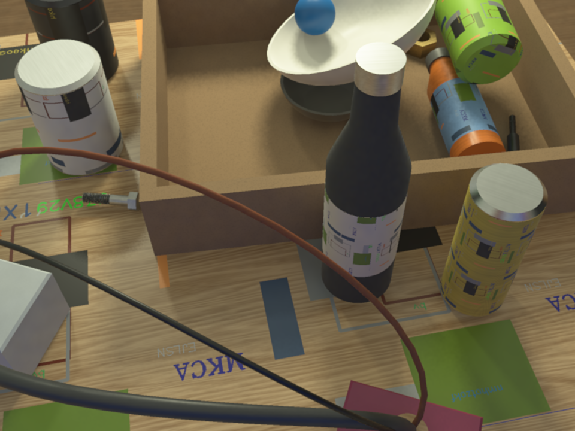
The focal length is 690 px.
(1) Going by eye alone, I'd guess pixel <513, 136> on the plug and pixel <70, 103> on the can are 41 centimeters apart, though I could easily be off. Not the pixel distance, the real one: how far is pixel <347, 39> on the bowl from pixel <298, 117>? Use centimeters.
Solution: 10
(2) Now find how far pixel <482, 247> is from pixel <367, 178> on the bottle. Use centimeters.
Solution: 10.3
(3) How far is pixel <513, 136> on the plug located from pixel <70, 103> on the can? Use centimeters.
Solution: 41.5
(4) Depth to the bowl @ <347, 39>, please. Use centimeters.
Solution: 72.2
